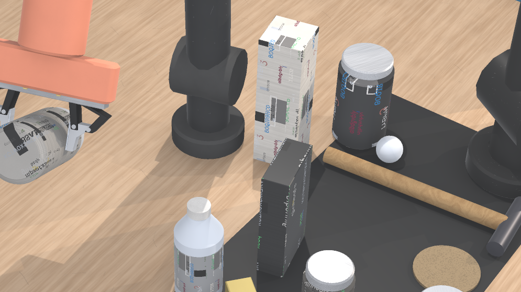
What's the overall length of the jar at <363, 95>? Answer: 16 cm
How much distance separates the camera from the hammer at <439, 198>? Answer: 171 cm
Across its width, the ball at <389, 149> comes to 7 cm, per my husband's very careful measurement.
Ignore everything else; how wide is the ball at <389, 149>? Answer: 7 cm
